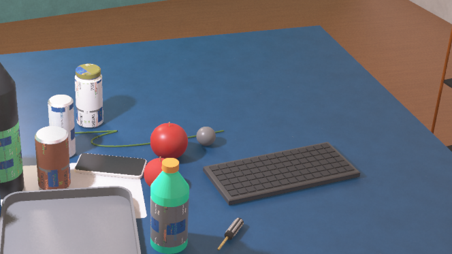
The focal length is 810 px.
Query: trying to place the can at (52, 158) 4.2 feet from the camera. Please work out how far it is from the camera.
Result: approximately 5.2 feet
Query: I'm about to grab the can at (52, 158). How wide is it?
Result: approximately 0.2 feet
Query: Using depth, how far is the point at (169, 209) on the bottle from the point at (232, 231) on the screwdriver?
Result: approximately 0.5 feet
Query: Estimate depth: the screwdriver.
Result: approximately 4.9 feet
